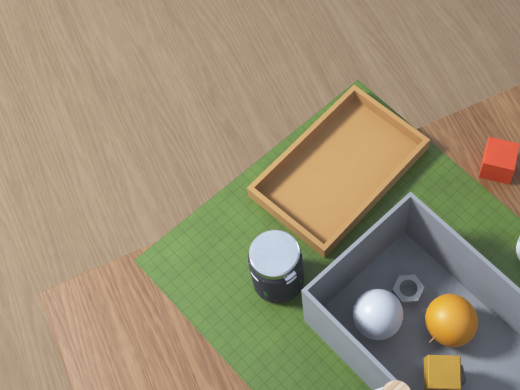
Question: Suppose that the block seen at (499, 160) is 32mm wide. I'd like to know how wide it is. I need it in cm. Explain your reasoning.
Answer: Real size ≈ 3.2 cm (given)
There's nothing to calculate: the width is 3.2 cm.
